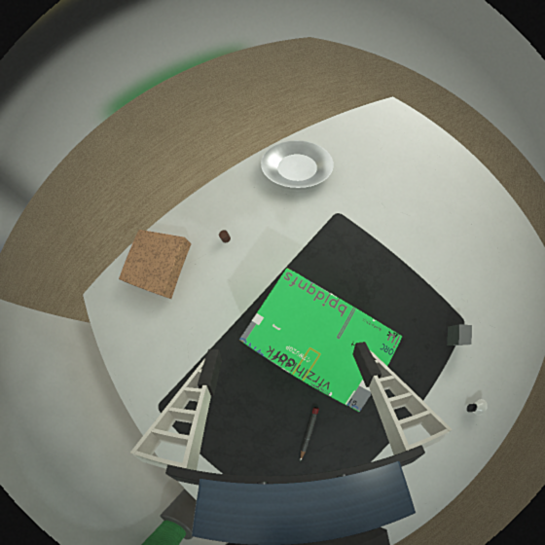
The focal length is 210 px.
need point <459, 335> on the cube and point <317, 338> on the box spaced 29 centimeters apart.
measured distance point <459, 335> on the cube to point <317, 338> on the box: 26 centimeters
